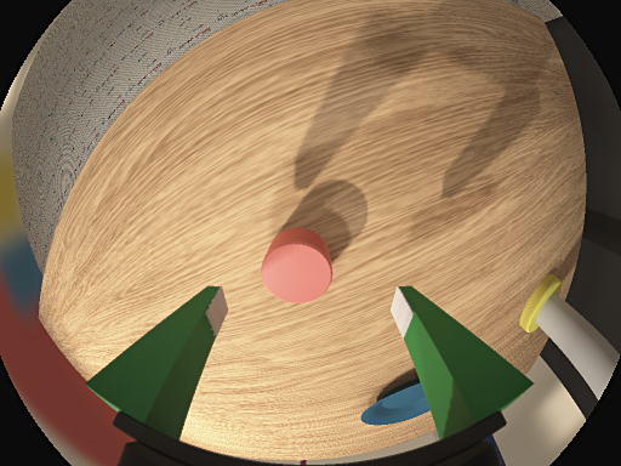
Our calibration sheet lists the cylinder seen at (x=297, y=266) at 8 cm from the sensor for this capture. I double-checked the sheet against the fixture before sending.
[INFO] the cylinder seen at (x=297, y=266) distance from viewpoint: 8 cm.
